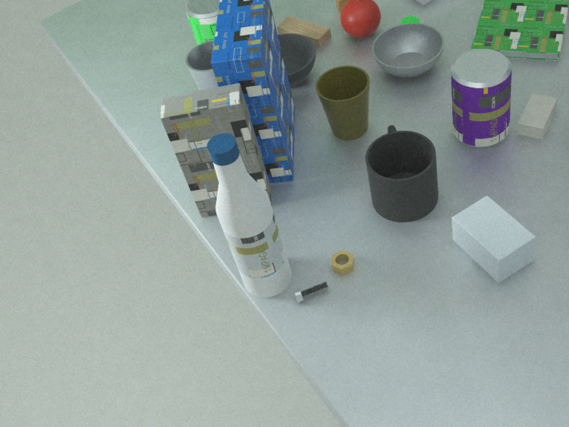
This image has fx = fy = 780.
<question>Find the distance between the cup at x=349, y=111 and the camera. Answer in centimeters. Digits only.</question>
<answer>104.1</answer>
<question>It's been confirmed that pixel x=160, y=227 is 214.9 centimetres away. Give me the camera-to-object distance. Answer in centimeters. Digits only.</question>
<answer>214.9</answer>
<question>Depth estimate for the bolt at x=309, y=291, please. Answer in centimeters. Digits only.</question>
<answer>92.4</answer>
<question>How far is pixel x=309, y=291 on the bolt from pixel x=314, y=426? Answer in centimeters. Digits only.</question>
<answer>84.2</answer>
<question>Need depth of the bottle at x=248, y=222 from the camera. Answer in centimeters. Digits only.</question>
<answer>84</answer>
